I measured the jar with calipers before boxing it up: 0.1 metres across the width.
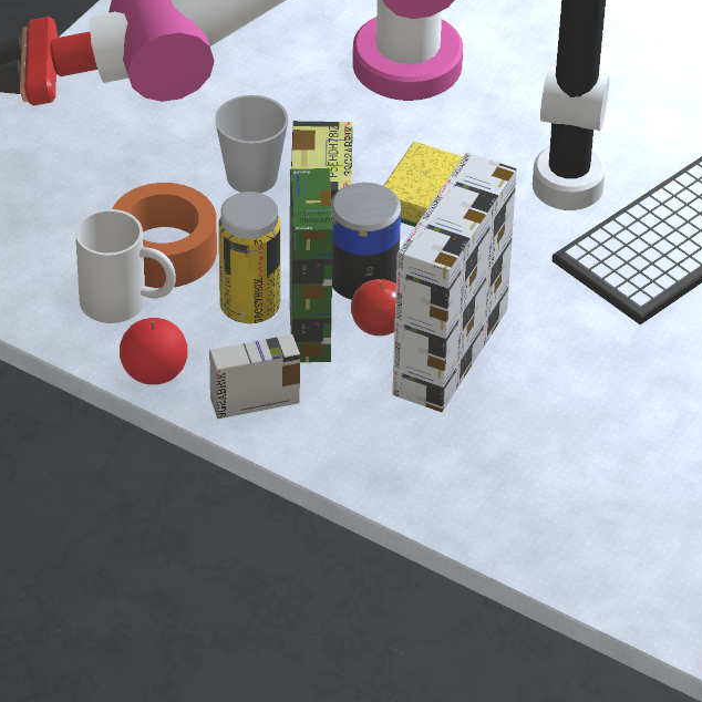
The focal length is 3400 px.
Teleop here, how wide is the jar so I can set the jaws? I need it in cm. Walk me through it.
True span ≈ 10.0 cm (given)
There's nothing to calculate: the width is 10.0 cm.
